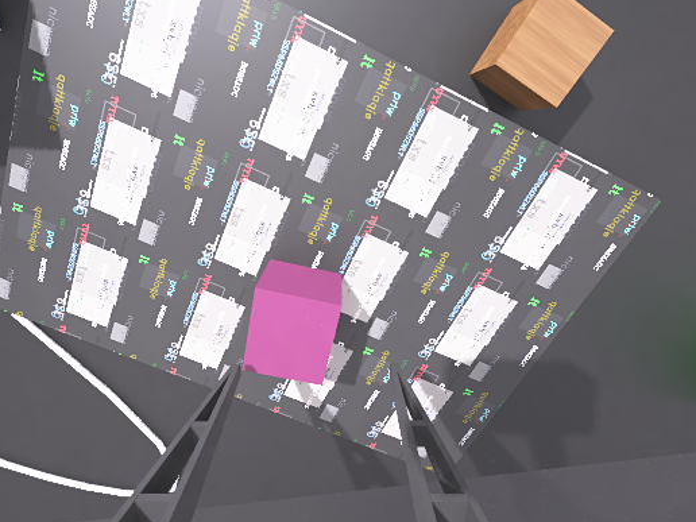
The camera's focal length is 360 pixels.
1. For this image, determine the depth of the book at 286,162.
Approximately 139 millimeters.
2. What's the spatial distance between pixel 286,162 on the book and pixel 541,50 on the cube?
Approximately 93 millimeters.
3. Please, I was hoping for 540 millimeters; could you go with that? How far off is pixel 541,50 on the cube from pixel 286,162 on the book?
Approximately 93 millimeters.
